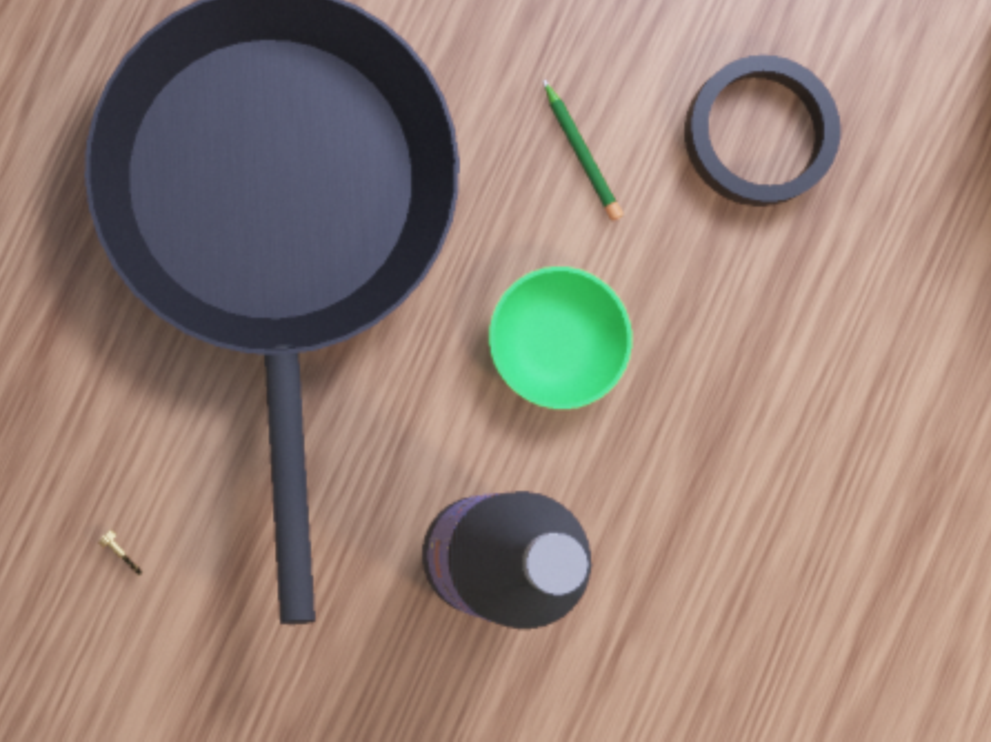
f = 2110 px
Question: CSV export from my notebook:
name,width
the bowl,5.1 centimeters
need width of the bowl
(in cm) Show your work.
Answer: Actual size ~ 5.1 cm (from the question)
So the width is 5.1 cm.
